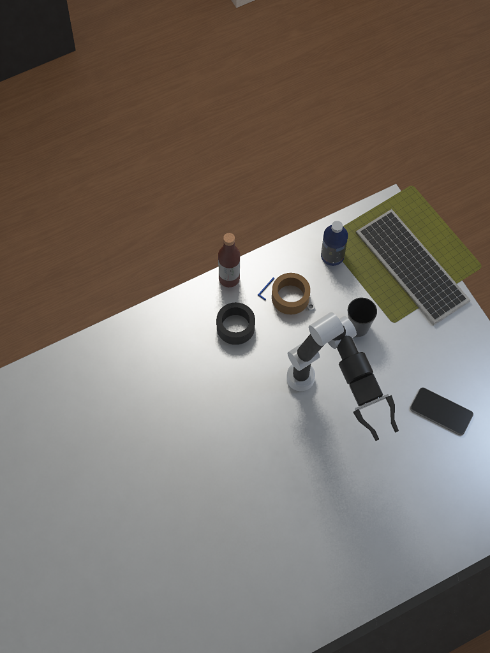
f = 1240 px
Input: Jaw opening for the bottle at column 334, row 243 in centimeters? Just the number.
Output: 6
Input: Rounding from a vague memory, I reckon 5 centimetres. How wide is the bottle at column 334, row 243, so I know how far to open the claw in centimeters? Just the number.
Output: 6
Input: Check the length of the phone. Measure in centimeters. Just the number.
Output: 16
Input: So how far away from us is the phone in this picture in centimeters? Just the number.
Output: 333
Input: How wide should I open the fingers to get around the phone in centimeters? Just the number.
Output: 8
